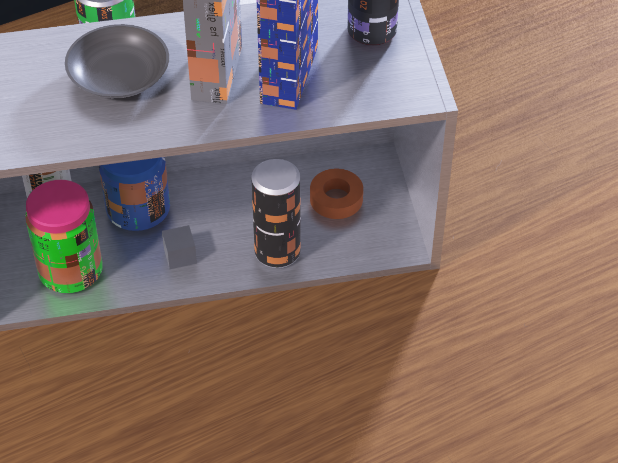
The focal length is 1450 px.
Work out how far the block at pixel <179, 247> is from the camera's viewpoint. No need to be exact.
approx. 1.6 m

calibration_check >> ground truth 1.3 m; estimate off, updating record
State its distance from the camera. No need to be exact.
1.3 m

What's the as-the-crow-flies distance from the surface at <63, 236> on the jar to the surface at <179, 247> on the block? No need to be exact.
approx. 0.1 m

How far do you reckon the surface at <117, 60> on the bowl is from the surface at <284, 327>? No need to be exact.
approx. 0.3 m

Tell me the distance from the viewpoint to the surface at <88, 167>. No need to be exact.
approx. 1.4 m

